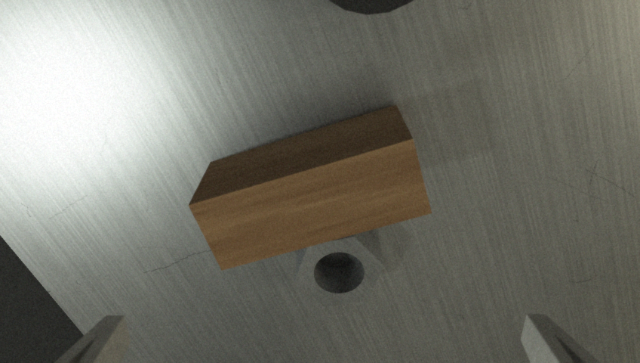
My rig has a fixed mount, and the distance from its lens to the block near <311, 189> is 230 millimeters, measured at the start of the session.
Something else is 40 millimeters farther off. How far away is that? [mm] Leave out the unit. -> 270
